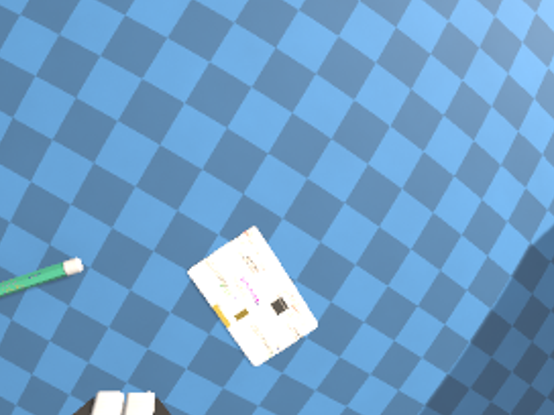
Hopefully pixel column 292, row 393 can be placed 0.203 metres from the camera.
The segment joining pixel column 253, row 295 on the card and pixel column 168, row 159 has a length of 0.107 metres.
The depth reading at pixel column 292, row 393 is 0.358 metres.
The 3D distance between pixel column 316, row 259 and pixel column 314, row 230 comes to 0.02 metres.
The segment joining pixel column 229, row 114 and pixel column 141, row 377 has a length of 0.189 metres.
